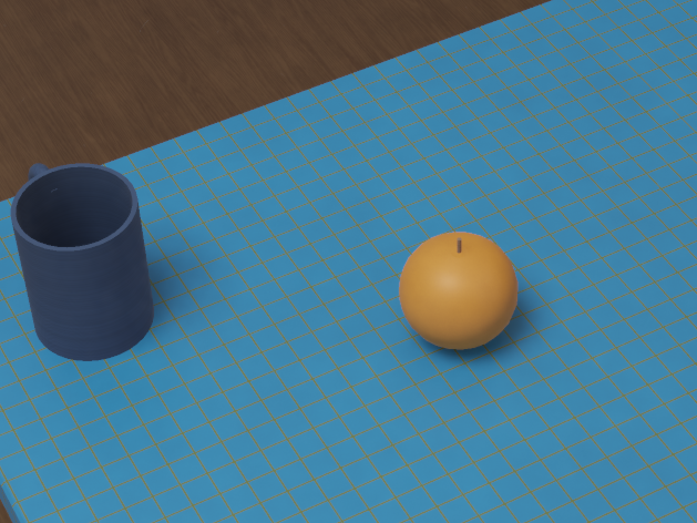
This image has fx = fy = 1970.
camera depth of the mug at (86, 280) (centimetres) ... 110.6
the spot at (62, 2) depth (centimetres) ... 248.3
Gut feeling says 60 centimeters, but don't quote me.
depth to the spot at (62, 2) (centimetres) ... 248.3
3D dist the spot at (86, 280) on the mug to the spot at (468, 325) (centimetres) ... 21.6
